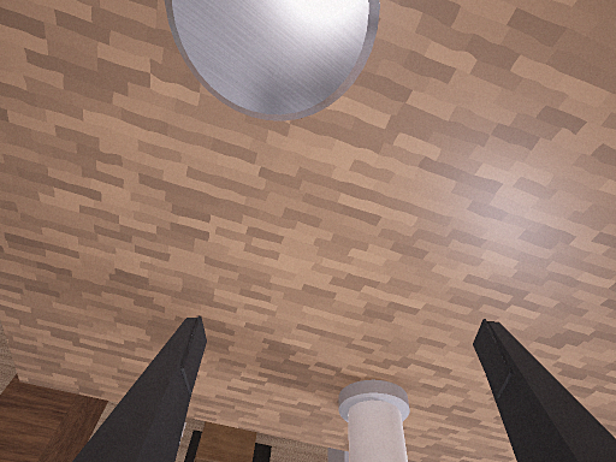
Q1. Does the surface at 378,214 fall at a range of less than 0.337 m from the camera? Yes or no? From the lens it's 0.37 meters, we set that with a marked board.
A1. no

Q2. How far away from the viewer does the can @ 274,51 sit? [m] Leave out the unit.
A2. 0.158

